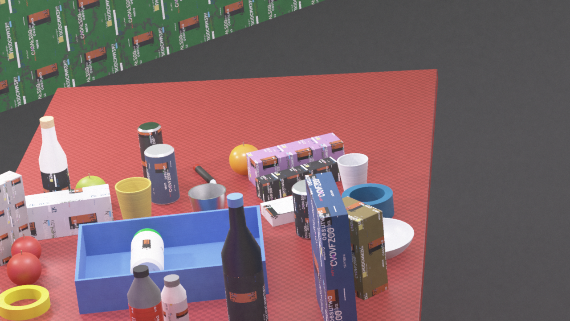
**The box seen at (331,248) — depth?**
12.8 feet

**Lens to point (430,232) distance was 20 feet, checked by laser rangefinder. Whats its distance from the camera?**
20 feet

